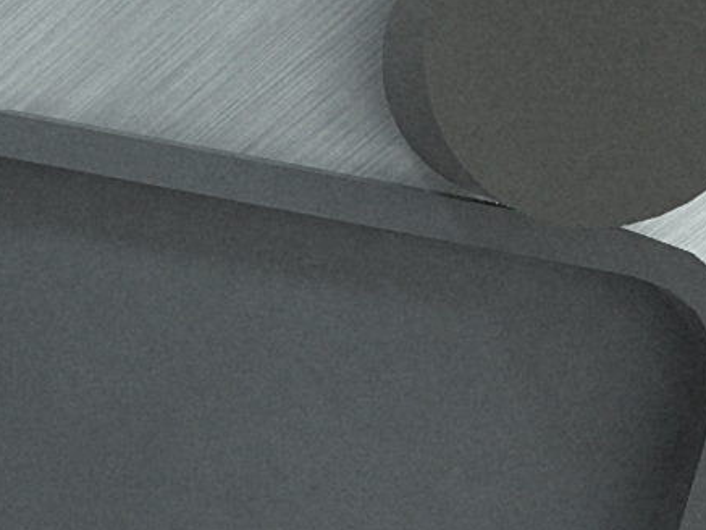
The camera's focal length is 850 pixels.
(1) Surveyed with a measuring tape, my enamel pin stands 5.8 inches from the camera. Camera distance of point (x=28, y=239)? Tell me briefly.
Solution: Depth: 6 inches.
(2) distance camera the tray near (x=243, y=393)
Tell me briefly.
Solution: Looks like 6.5 inches.
